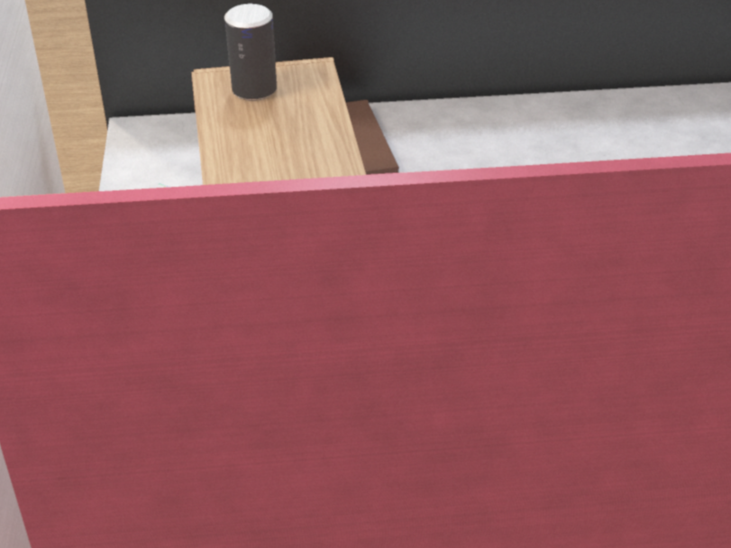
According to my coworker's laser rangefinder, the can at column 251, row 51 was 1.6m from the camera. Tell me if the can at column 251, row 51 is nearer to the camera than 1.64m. yes
